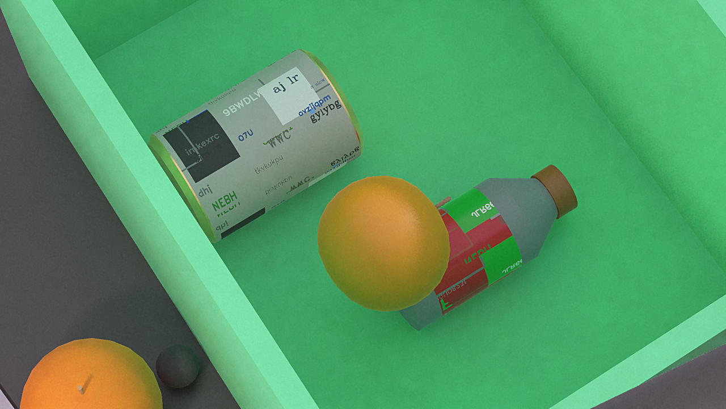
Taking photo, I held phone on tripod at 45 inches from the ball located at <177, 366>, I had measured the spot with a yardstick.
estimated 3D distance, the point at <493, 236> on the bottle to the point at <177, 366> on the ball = 8 inches
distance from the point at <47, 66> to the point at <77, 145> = 5 inches
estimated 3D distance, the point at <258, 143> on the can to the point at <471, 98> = 7 inches
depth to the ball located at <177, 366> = 45 inches
